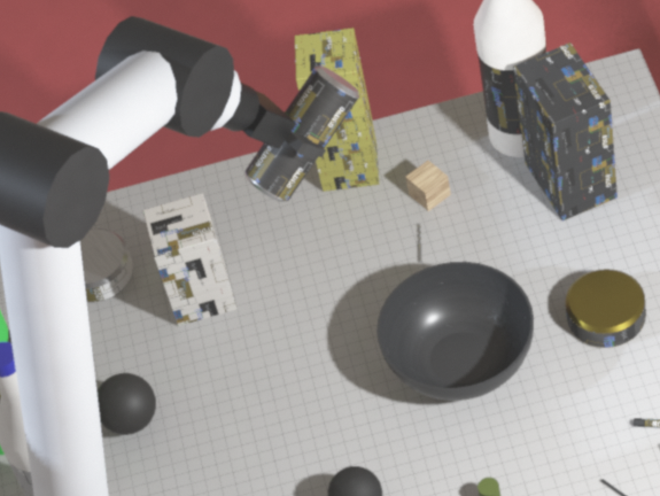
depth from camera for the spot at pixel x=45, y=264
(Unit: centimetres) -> 182 cm
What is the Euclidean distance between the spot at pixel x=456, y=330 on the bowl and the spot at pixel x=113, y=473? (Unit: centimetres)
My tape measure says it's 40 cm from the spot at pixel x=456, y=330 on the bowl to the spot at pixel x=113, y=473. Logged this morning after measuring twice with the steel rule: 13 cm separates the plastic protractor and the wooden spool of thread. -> 40 cm
